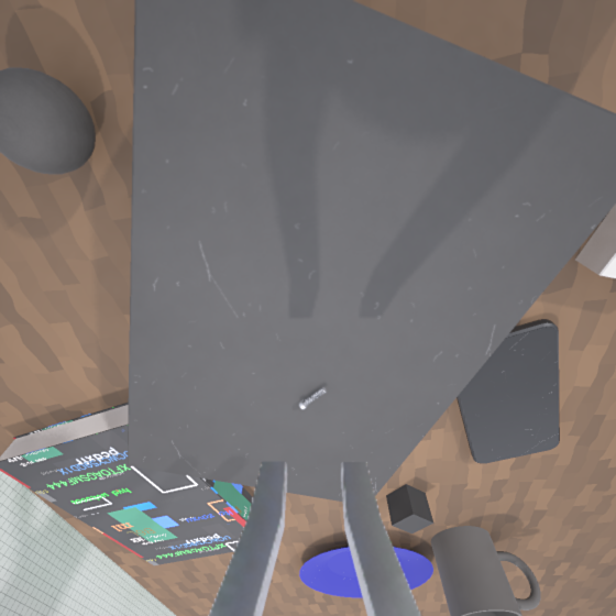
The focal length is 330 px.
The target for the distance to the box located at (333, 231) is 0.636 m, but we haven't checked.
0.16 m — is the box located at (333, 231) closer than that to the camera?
yes
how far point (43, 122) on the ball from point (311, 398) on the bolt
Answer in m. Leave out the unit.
0.173
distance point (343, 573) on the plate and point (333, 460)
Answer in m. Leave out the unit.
0.406
